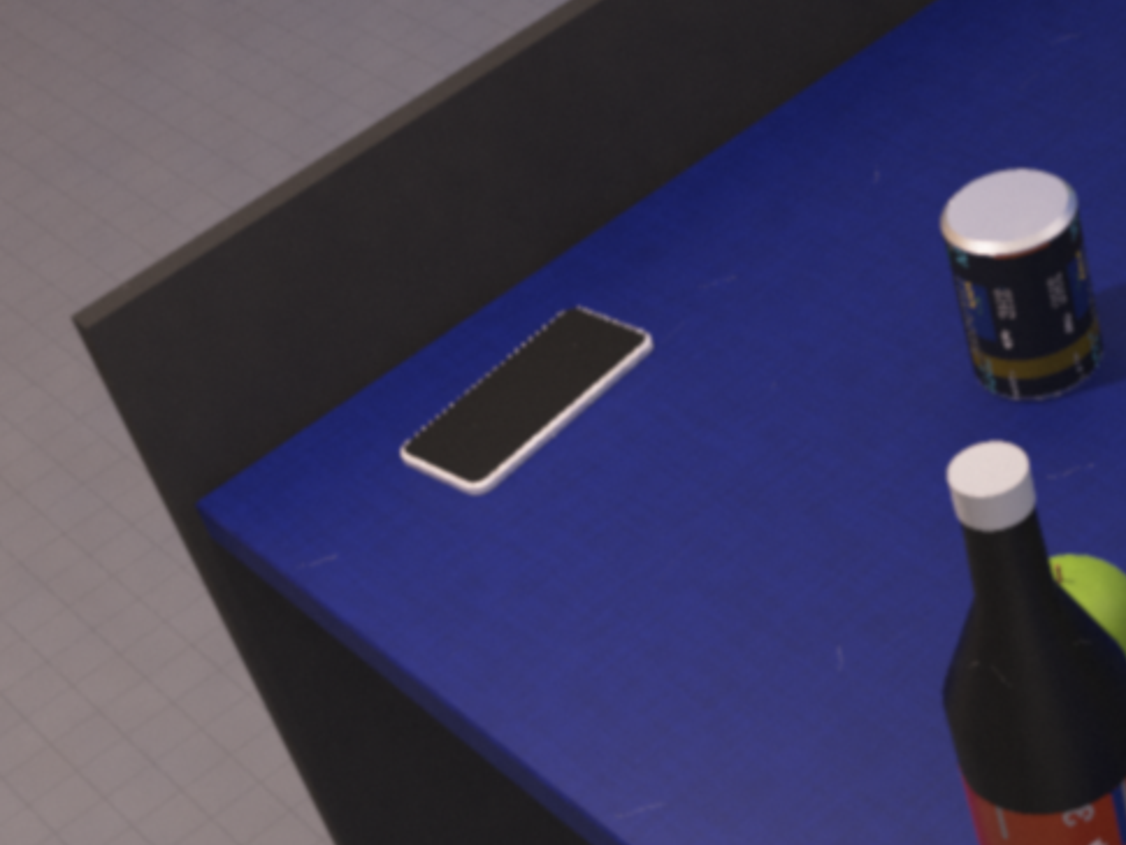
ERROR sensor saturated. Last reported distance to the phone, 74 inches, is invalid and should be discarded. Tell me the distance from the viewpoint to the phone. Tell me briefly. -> Roughly 61.9 inches from the viewpoint.
